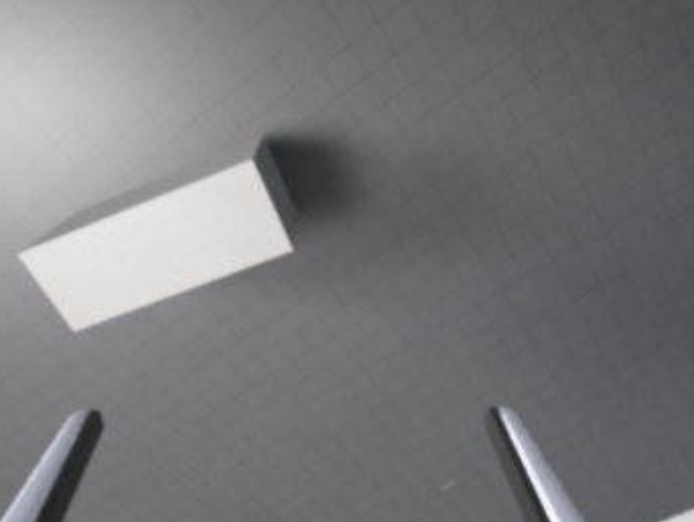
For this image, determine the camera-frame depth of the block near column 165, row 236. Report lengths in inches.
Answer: 4 inches.
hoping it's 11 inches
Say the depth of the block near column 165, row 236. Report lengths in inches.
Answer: 4 inches.
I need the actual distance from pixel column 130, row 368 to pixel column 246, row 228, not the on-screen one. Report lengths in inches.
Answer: 4 inches.
